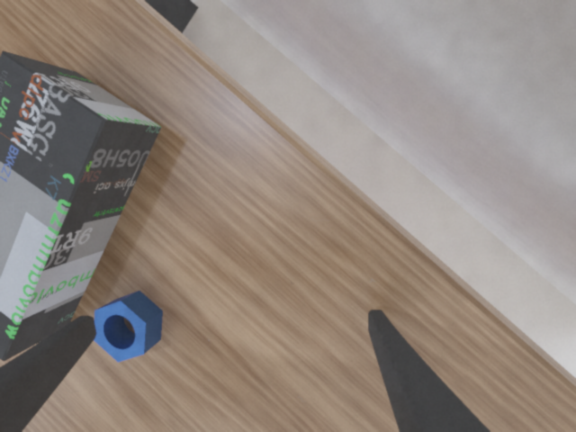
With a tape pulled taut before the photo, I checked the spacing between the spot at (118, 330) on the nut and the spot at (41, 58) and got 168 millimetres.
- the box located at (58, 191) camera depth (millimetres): 172
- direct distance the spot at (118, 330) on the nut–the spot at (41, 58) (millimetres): 168
